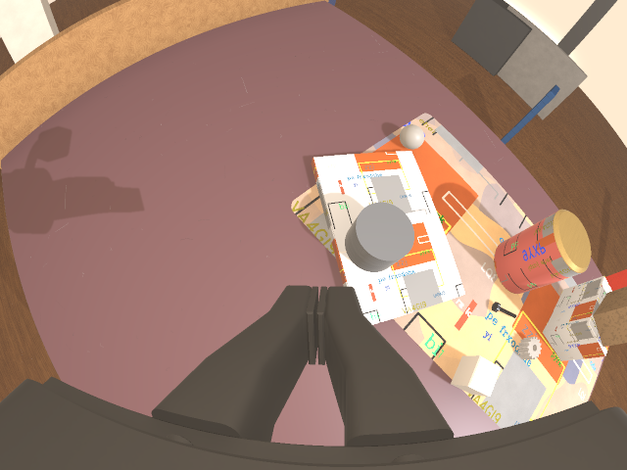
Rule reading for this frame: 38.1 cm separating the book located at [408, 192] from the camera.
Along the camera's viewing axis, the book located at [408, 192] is 38.1 cm out.
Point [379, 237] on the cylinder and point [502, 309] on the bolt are 22.5 cm apart.
